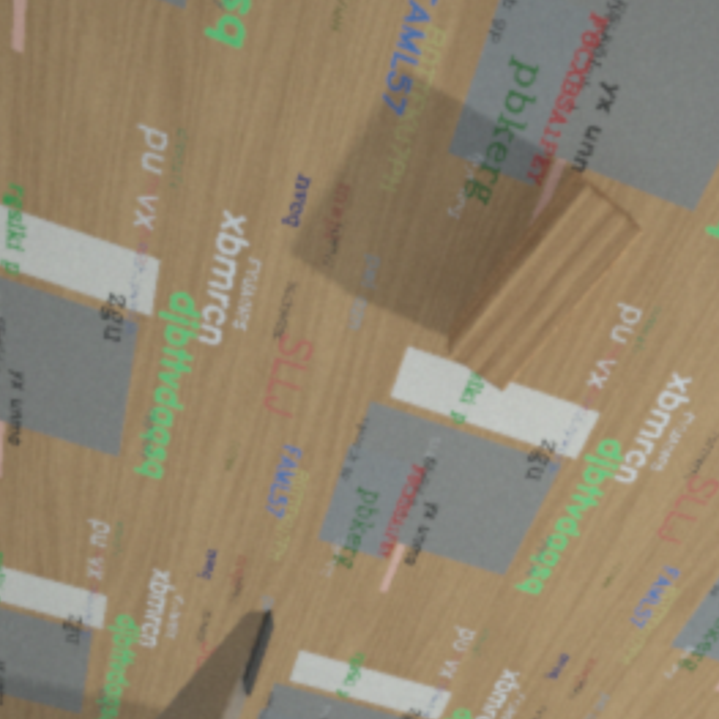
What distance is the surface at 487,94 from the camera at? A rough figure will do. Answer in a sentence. The distance from the camera to the surface at 487,94 is 0.26 meters.
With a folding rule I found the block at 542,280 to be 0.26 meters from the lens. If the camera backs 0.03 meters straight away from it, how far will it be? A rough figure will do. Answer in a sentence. It works out to 0.29 meters.
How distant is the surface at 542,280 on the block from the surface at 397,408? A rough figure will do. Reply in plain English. Straight-line distance, the surface at 542,280 on the block to the surface at 397,408: 0.1 meters.
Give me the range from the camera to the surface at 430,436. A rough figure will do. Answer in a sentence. The depth at the surface at 430,436 is 0.33 meters.
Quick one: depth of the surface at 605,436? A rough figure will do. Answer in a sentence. The distance between the lens and the surface at 605,436 is 0.32 meters.
